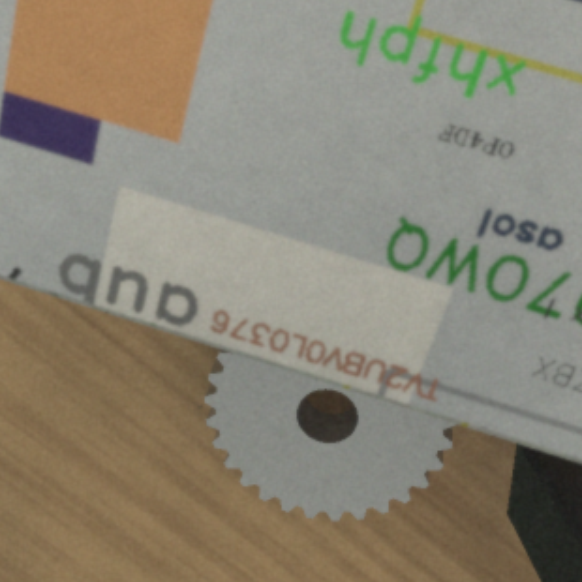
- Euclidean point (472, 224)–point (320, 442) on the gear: 8.9 cm.
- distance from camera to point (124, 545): 17.8 cm.
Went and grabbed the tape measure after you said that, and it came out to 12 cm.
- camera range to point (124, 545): 12 cm.
